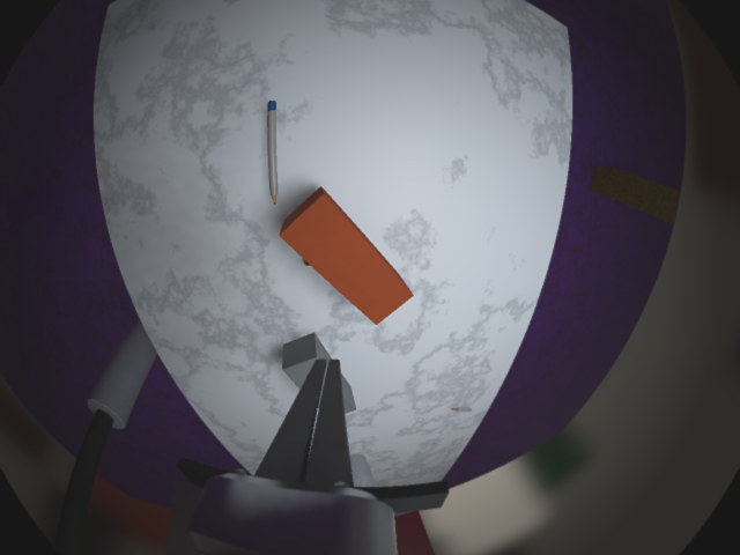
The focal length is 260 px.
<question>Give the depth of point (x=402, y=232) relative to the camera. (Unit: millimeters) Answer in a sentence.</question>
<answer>Its depth is about 241mm.</answer>
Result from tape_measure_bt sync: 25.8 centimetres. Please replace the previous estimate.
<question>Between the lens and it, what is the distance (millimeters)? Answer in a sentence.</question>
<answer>The answer is 258mm.</answer>
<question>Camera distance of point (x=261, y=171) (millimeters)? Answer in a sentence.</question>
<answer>The camera is 200mm from point (x=261, y=171).</answer>
